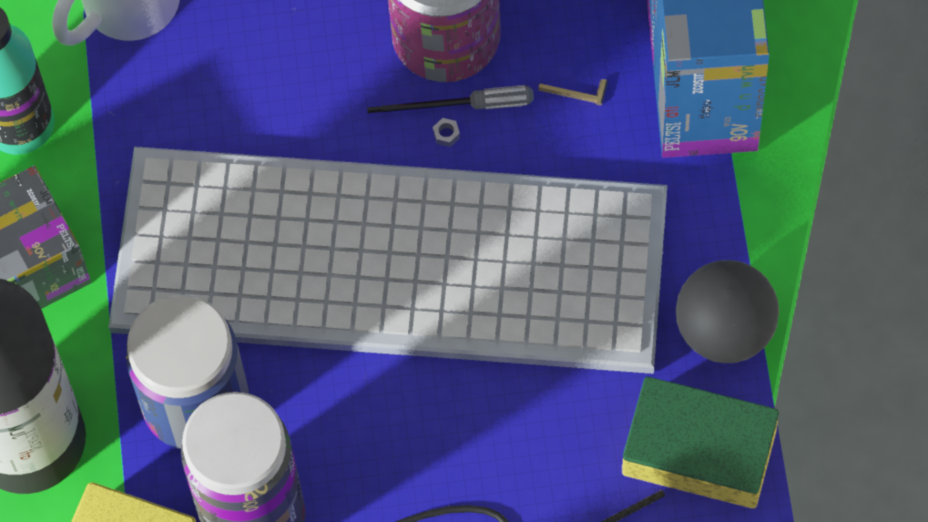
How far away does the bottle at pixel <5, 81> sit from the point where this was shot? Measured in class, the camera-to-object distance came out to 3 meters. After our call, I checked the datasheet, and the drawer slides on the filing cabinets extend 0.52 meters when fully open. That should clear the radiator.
3 meters
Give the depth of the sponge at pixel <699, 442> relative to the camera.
2.96 meters
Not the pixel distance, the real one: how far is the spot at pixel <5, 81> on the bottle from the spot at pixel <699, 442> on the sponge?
0.67 meters
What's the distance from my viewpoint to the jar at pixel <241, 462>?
2.79 meters
